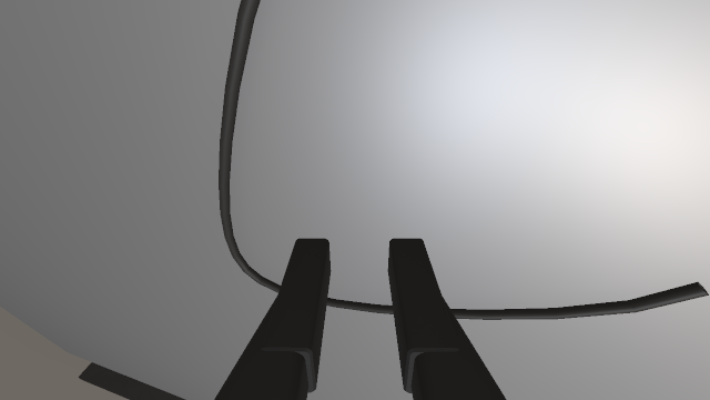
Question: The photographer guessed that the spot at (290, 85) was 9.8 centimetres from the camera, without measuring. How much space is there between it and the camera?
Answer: 11.1 centimetres.

